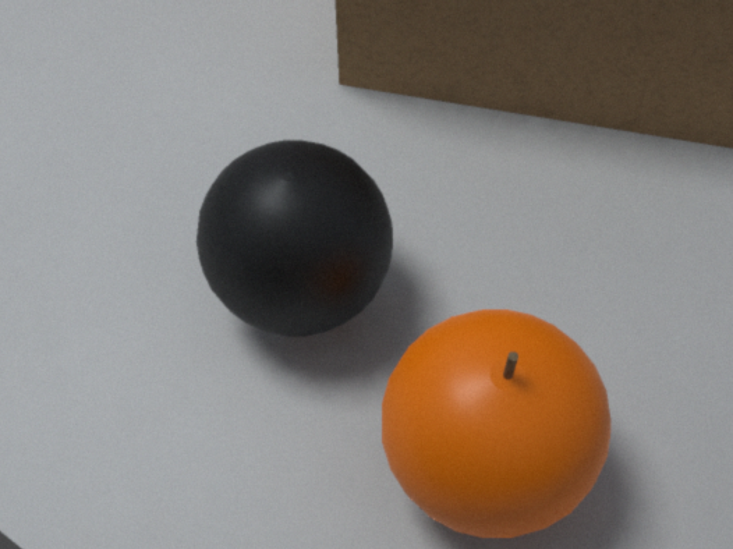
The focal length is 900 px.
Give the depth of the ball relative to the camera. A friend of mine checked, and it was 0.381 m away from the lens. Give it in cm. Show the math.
Depth ≈ 38.1 cm, as given
No estimate is needed, so the answer is 38.1 cm.
